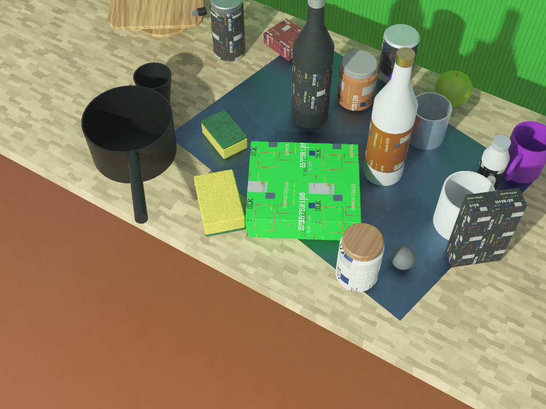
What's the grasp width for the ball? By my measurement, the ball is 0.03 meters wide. 0.03 meters.
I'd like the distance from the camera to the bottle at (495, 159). 0.93 meters.
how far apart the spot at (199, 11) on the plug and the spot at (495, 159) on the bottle 0.48 meters.
